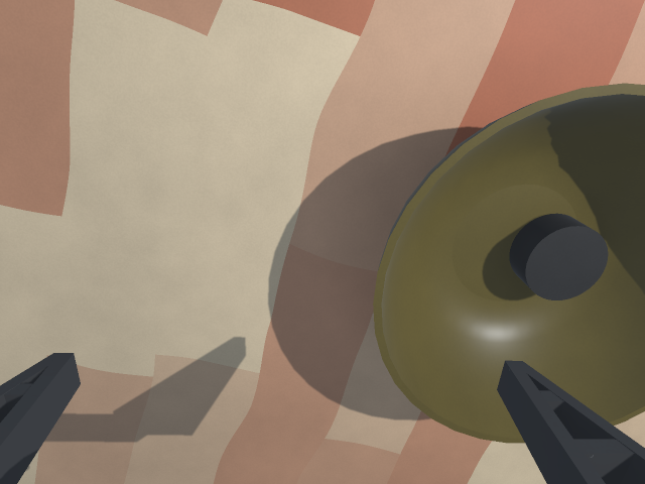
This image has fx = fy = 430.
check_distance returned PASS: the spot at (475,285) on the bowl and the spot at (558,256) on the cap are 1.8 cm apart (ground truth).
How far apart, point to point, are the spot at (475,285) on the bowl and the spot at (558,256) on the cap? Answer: 1.8 cm.
